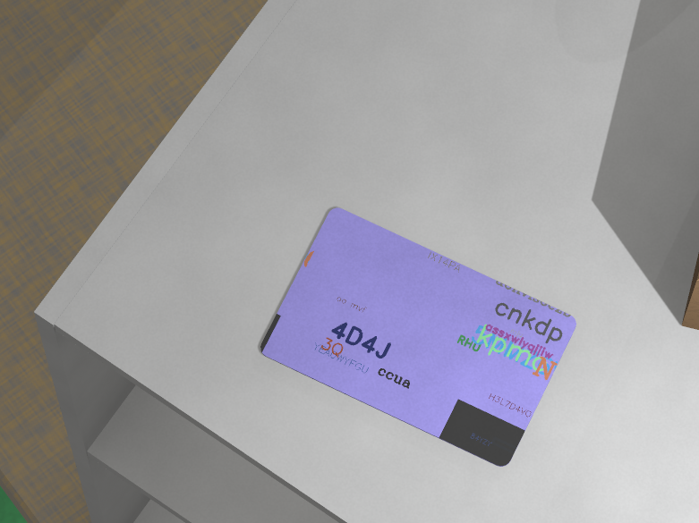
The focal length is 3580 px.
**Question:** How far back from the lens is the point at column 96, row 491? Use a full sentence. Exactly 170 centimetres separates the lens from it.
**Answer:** The camera sees the point at column 96, row 491 at a depth of 170 centimetres.

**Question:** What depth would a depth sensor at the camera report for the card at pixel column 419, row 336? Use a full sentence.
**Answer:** The range from the camera to the card at pixel column 419, row 336 is 143 centimetres.

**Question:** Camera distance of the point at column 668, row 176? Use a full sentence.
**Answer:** Measured from the camera, the point at column 668, row 176 is 145.2 centimetres away.

